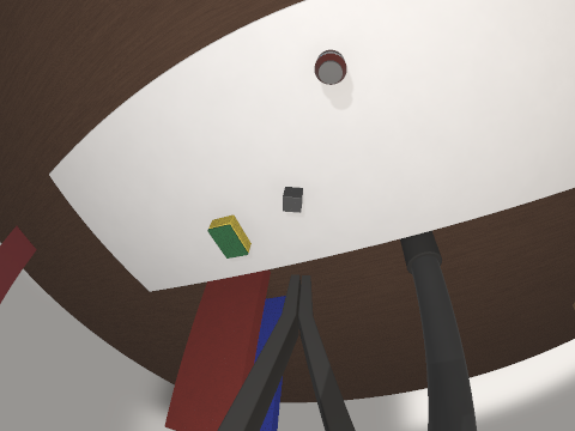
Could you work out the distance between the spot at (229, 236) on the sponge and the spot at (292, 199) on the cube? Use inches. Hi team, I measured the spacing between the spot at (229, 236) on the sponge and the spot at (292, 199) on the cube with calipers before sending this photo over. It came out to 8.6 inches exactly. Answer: 8.6 inches
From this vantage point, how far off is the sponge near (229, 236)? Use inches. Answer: 29.6 inches
